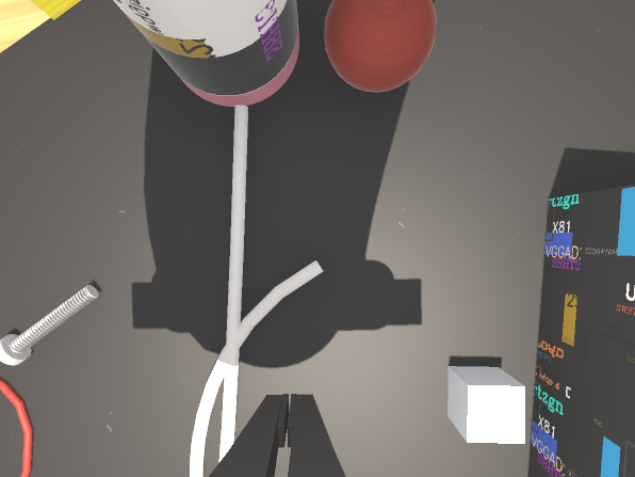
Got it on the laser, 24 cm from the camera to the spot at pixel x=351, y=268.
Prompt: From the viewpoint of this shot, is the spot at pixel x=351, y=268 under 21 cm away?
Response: no

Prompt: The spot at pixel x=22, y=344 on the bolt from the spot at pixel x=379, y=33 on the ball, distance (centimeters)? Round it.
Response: 27 cm

